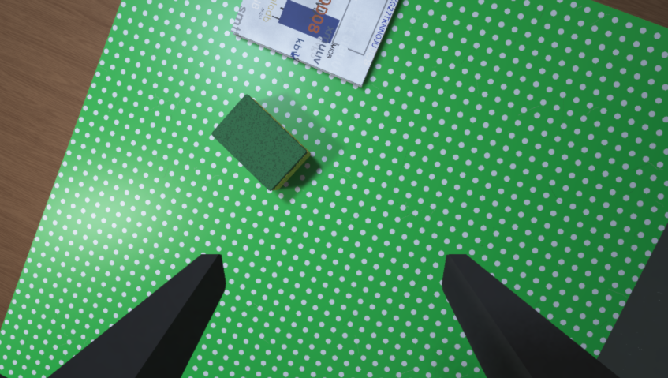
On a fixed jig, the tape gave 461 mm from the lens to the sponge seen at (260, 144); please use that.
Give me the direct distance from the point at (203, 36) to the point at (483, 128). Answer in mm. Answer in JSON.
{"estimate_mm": 505}
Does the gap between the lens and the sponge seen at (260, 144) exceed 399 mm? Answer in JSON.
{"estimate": true}
